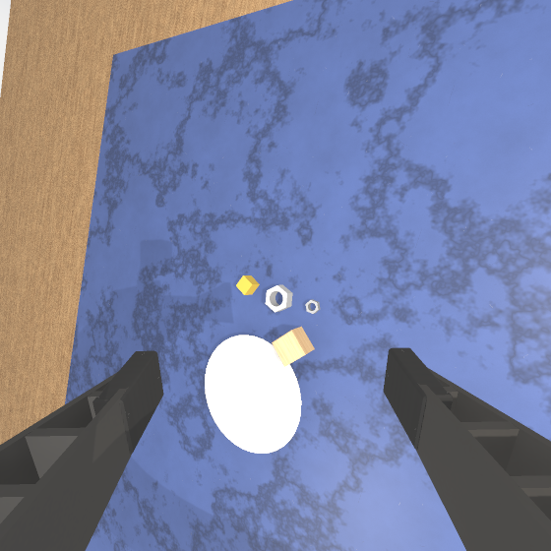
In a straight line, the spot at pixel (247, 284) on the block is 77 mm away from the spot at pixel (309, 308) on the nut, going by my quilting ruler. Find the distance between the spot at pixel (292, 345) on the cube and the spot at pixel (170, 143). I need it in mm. 347
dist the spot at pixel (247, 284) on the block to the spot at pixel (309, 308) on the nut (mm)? 77
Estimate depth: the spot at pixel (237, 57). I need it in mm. 355
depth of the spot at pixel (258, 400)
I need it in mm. 324
